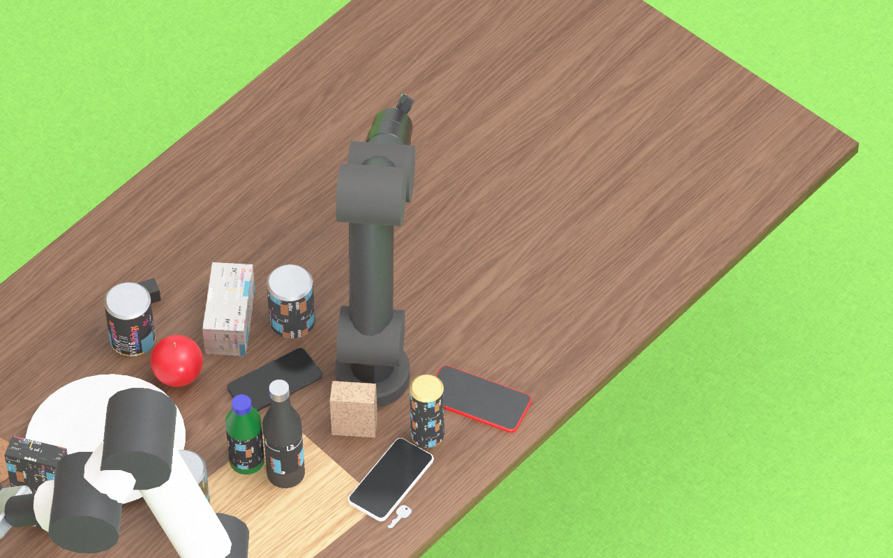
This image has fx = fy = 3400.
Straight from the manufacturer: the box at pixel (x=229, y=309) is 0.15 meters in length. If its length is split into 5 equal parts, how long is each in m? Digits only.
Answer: 0.03
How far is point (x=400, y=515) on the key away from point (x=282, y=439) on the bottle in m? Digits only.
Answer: 0.23
